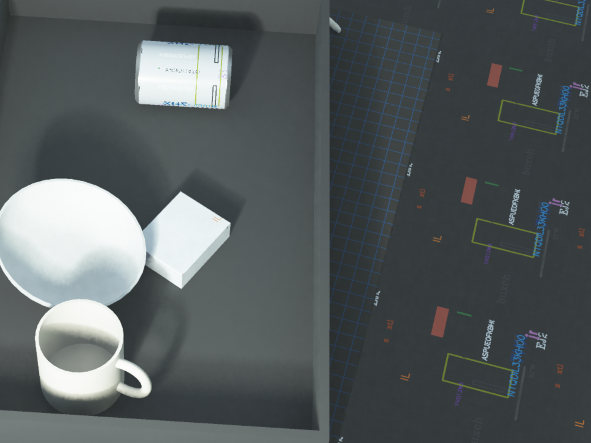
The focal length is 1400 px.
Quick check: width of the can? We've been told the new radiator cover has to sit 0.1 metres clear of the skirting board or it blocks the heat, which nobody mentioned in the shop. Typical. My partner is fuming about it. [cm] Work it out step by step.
Depth ≈ 162.4 cm
Edges: (181, 105), (185, 43)
Size in pixels = √((185 - 181)² + (105 - 43)²) = 62 px
Real size = depth · size in pixels / focal length = 162.4 · 62 / 1400 = 7.2 cm
